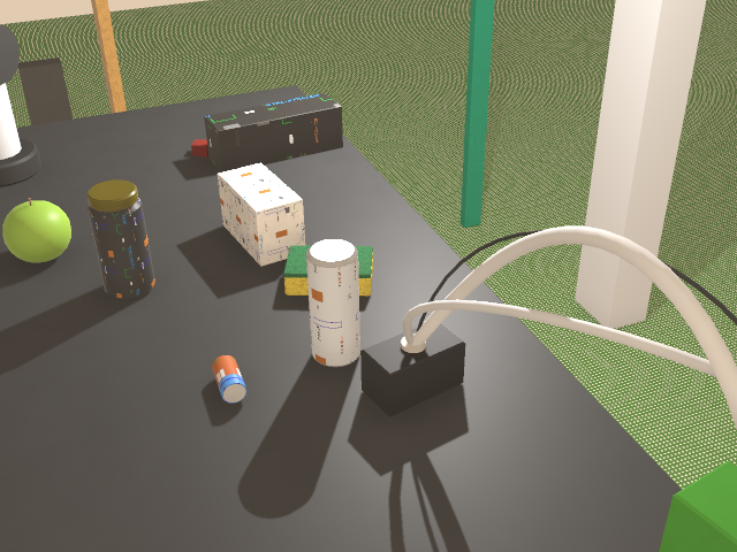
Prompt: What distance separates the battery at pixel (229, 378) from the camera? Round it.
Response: 0.89 m

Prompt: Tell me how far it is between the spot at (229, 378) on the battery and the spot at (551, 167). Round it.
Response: 2.72 m

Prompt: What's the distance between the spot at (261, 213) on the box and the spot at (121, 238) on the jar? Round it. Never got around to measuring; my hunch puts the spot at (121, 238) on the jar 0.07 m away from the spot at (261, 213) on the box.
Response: 0.17 m

